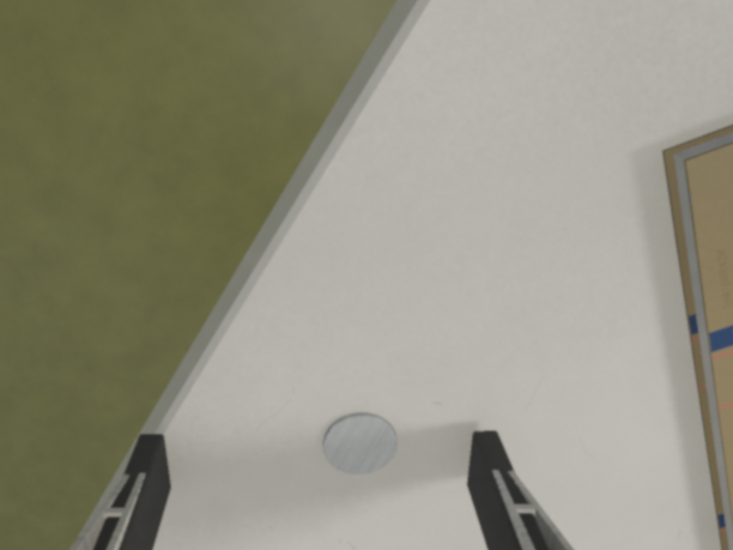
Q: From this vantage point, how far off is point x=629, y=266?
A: That's 16.1cm.
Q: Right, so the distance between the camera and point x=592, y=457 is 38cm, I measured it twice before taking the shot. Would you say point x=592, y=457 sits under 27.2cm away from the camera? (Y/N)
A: N.
